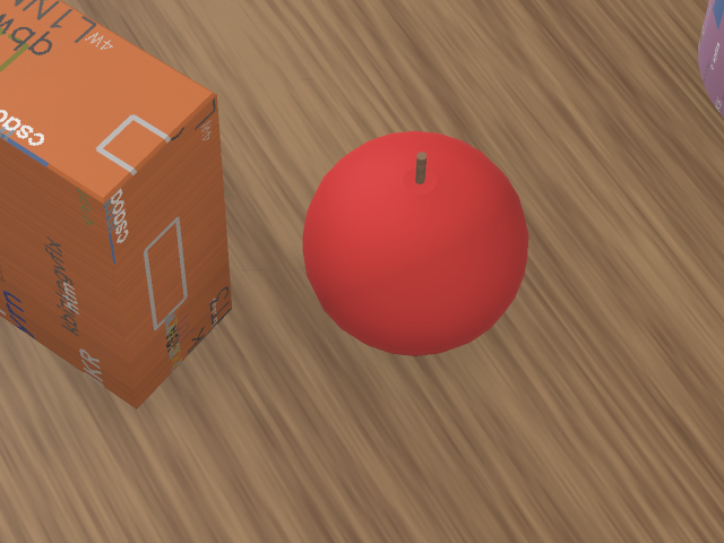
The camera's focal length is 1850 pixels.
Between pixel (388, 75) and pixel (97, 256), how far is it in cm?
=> 15.3 cm.
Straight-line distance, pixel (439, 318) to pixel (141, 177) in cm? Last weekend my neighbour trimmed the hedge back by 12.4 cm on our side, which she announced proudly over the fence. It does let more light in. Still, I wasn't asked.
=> 9 cm.
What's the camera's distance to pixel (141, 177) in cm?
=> 42.7 cm.
